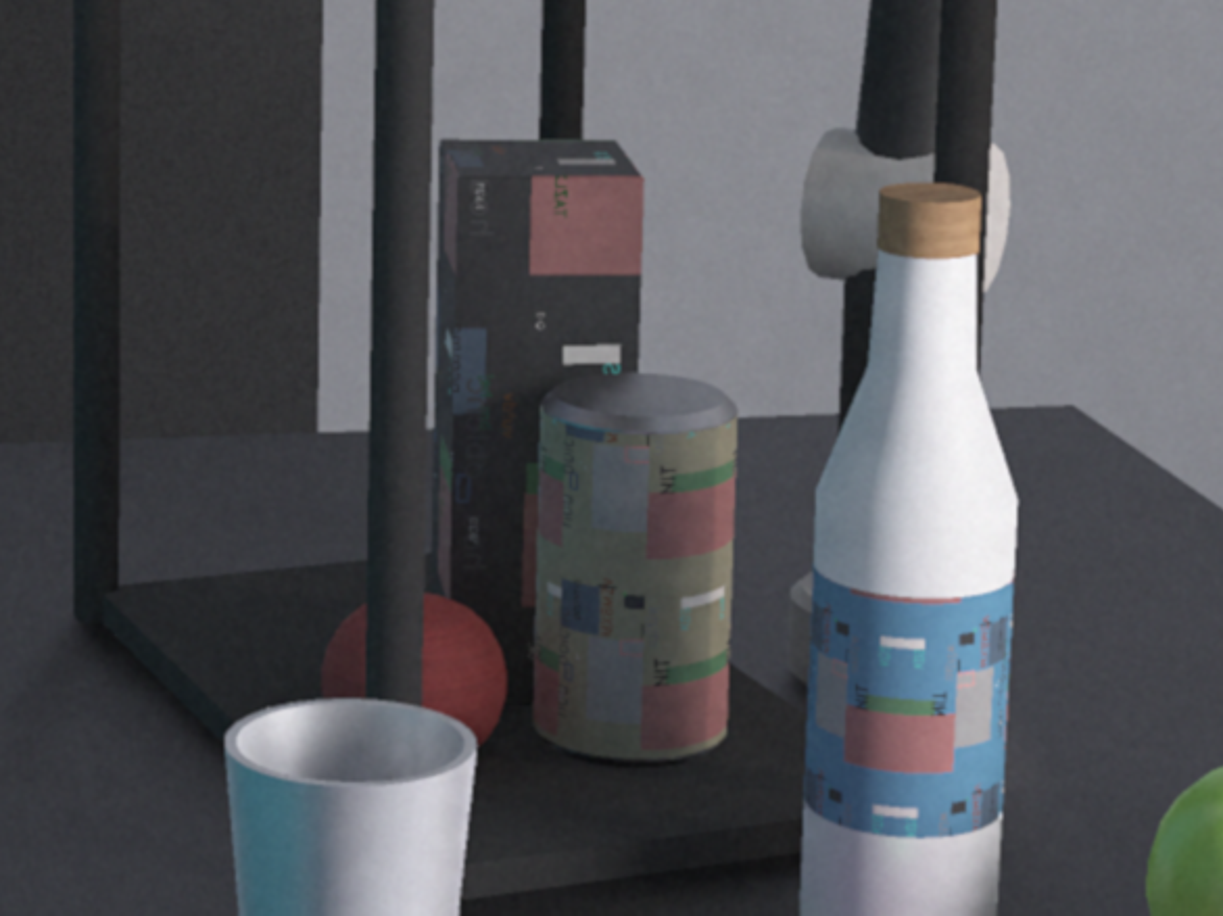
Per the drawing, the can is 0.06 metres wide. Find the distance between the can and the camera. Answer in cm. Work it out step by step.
Real span ≈ 6.0 cm (given)
Endpoints: (537, 568), (731, 572)
Span in the image = √((731 - 537)² + (572 - 568)²) = 194 px
Focal length ≈ 3720 px
Distance = focal length × real span / span in the image = 3720 × 6.0 / 194 = 115.1 cm
